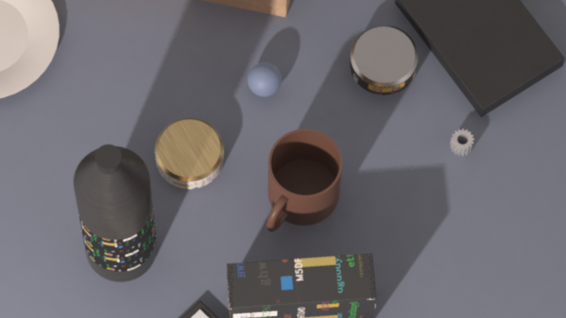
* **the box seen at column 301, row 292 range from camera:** 9.8 feet.
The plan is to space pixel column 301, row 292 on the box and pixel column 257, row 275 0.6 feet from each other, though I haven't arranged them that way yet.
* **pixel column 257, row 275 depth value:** 9.8 feet.
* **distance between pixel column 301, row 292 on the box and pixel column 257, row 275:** 0.2 feet.
